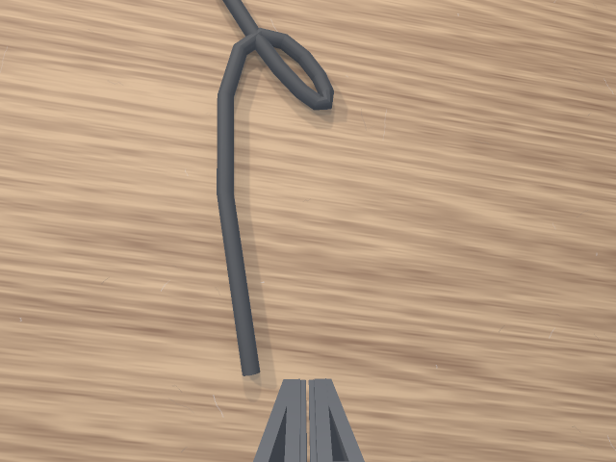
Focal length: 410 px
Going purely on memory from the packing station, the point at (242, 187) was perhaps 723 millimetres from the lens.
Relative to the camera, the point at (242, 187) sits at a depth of 162 millimetres.
